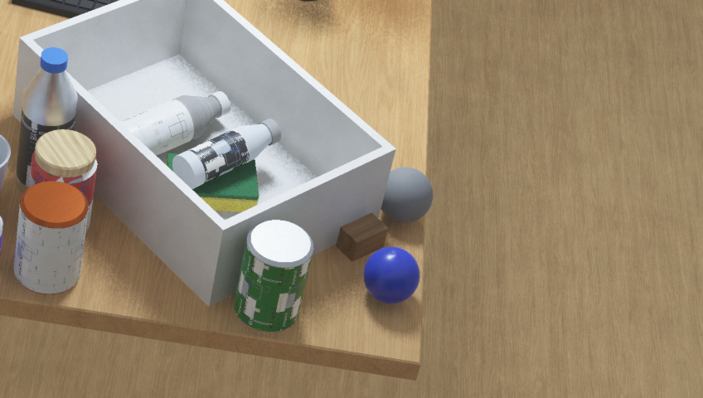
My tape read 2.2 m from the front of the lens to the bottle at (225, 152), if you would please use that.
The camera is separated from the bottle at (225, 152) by 2.2 m.
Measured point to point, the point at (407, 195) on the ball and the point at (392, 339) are 0.18 m apart.
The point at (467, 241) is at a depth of 3.53 m.
